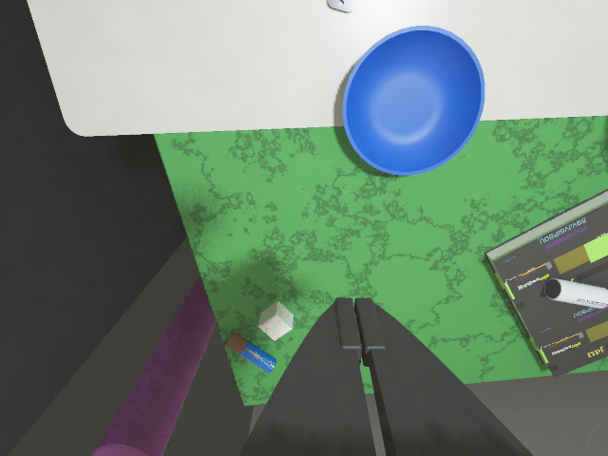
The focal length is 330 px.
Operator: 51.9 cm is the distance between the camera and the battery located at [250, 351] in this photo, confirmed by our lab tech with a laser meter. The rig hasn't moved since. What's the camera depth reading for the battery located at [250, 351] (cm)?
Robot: 51.9 cm
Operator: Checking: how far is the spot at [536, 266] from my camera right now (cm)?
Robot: ~44.2 cm
